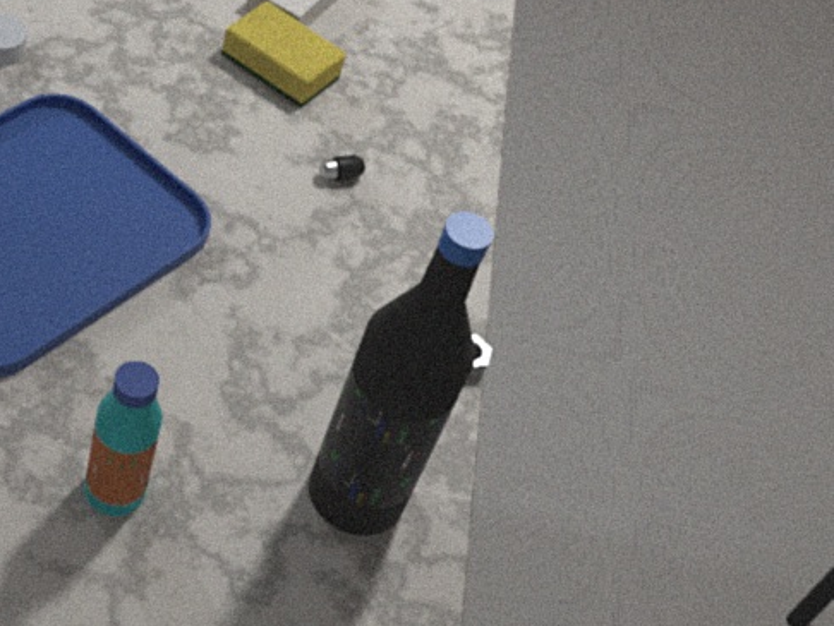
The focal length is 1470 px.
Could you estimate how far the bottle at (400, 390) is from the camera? 37.7 inches
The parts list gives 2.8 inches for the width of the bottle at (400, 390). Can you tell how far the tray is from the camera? 47.1 inches
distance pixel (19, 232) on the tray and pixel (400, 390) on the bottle 15.7 inches
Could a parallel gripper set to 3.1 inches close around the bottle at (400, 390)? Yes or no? yes
